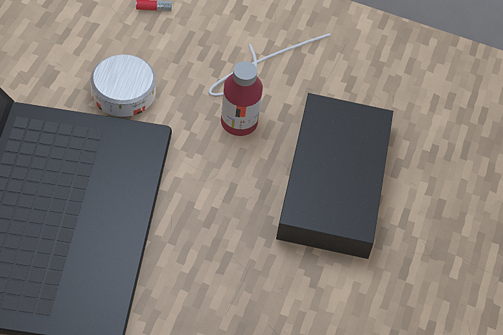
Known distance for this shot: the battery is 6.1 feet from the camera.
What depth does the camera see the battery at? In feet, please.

6.1 feet

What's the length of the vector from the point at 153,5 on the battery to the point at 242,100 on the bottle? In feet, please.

1 foot

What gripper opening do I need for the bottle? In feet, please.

0.2 feet

